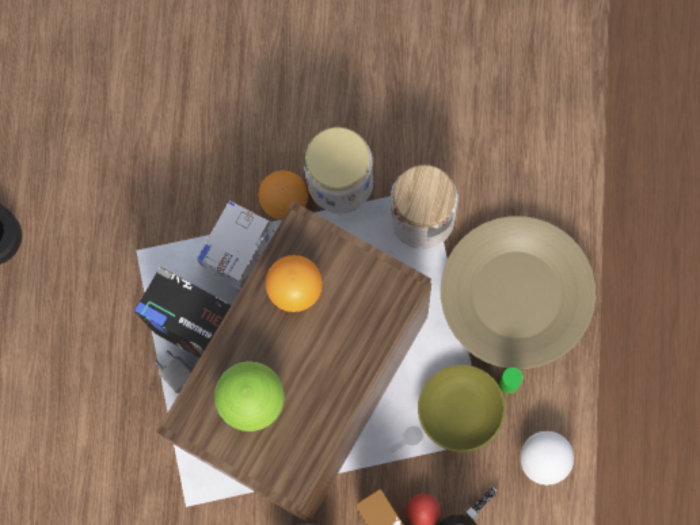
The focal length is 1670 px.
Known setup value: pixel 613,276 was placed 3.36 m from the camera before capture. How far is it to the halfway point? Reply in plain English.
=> That would be 1.68 m.
